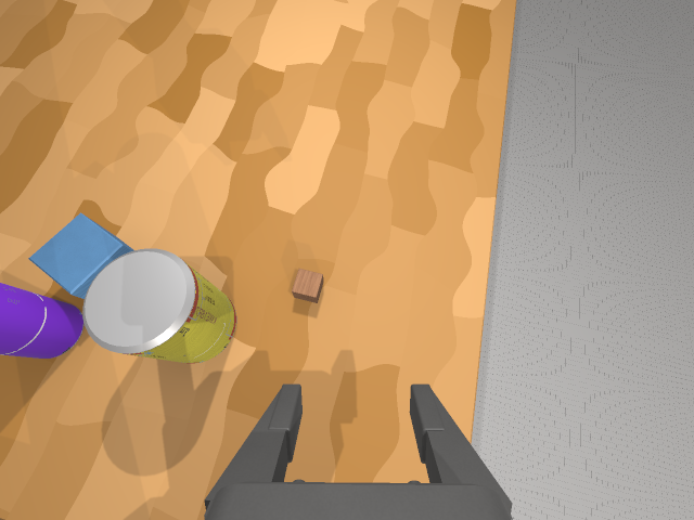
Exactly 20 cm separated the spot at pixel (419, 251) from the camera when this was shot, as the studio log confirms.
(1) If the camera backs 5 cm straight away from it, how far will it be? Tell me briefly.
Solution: That comes to 25 cm.
